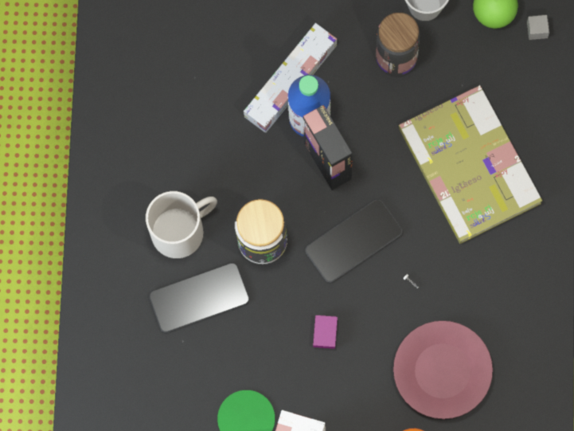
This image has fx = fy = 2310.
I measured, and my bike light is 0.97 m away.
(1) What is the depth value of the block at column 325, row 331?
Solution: Around 3.81 m.
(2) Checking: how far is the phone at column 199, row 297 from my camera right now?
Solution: That's 3.84 m.
